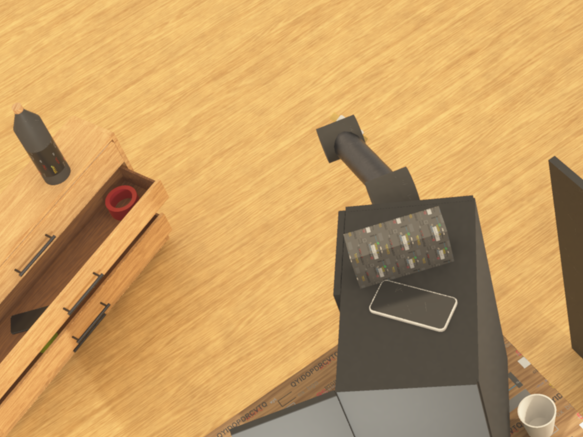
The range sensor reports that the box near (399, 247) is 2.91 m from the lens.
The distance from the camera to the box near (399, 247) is 2.91 m.
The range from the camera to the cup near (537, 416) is 3.53 m.
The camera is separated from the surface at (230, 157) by 5.77 m.
